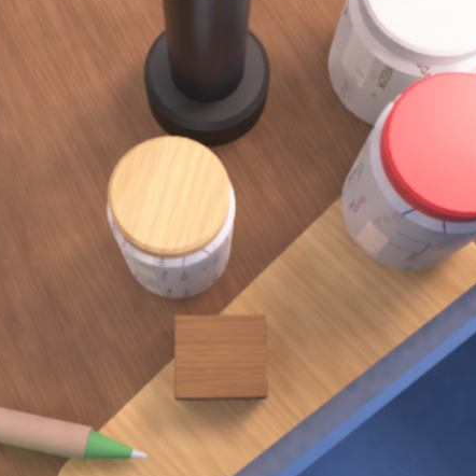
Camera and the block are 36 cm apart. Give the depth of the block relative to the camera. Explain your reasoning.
Distance = 36.0 cm, as given
Answer: 36.0 cm
